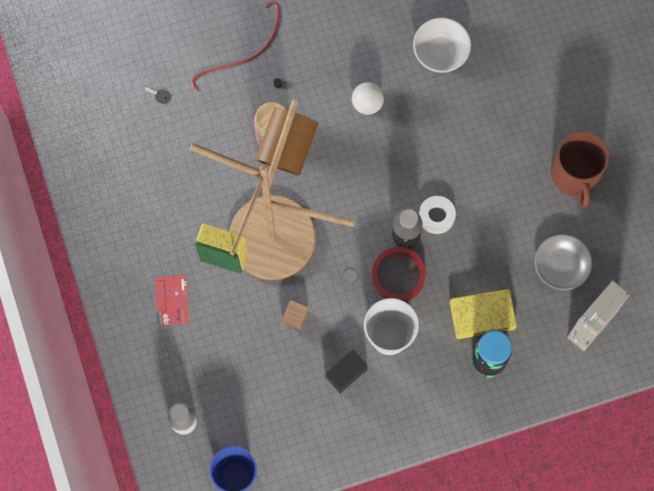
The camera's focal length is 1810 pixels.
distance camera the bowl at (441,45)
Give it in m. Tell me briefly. The distance between the lens and the bowl at (441,45) is 3.25 m.
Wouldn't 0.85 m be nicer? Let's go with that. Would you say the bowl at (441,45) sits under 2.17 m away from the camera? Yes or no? No.
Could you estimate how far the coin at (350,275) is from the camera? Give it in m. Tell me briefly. The coin at (350,275) has a depth from the camera of 3.15 m.
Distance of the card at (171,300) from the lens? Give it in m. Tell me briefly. Relative to the camera, the card at (171,300) sits at a depth of 3.14 m.
